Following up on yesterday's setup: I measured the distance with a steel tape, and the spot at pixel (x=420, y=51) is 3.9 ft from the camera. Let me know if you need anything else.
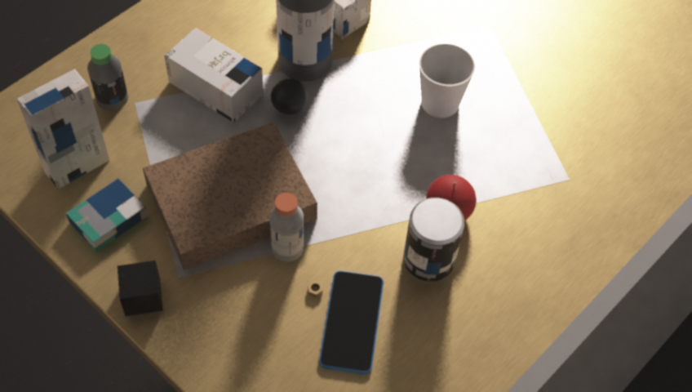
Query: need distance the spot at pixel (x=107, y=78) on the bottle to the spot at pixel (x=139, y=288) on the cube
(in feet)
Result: 0.8
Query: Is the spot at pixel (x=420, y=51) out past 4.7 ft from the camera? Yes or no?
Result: No
